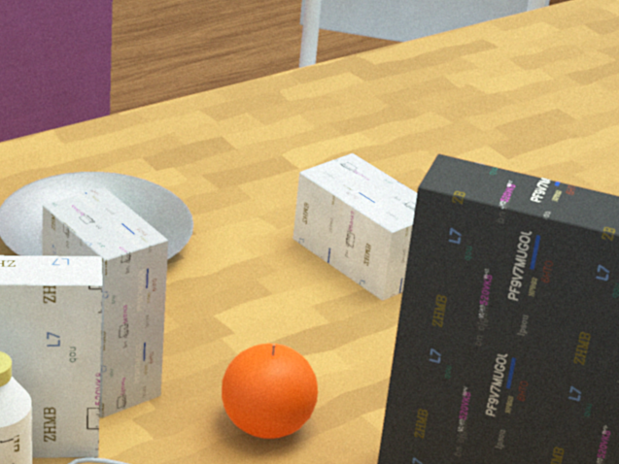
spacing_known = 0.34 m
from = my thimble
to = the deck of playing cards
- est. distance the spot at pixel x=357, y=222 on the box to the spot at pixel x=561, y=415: 0.37 m
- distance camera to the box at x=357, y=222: 1.53 m
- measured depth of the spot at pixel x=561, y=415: 1.22 m
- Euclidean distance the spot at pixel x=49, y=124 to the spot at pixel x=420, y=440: 2.1 m
